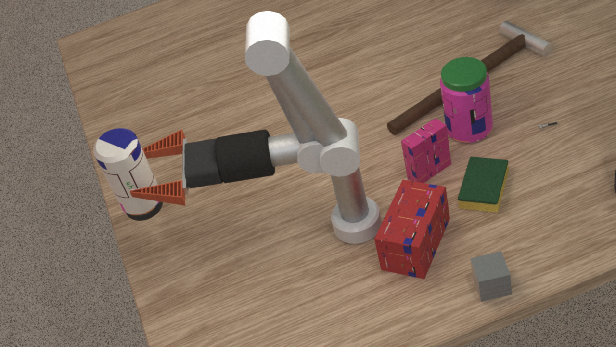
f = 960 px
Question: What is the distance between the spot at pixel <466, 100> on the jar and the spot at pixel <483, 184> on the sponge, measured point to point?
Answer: 0.14 m.

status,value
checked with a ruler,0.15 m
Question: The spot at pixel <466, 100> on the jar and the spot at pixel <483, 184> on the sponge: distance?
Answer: 0.15 m.

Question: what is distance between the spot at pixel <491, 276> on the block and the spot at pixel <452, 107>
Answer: 0.35 m.

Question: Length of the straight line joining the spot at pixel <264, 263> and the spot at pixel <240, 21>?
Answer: 0.72 m.

